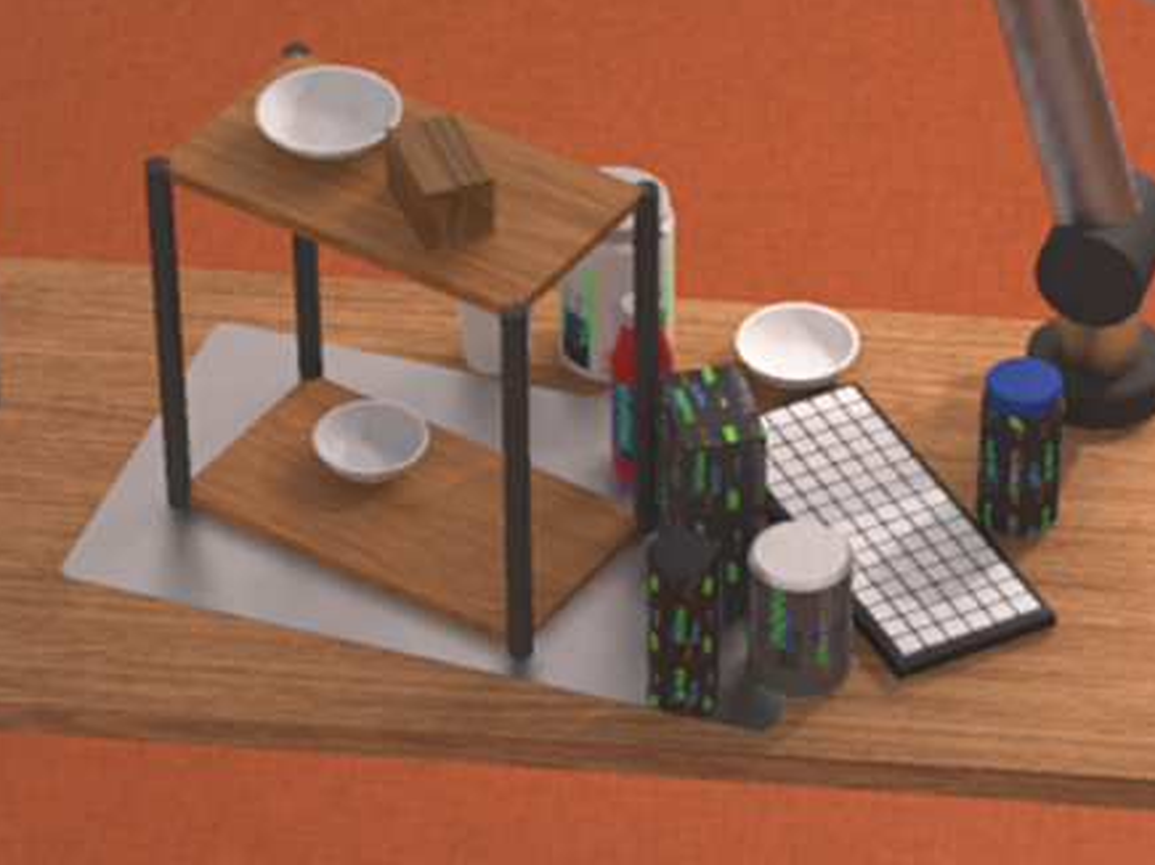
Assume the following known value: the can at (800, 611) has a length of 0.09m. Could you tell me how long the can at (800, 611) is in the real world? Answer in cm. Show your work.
Actual span = 9.0 cm (as stated)
No estimate is needed, so the answer is 9.0 cm.
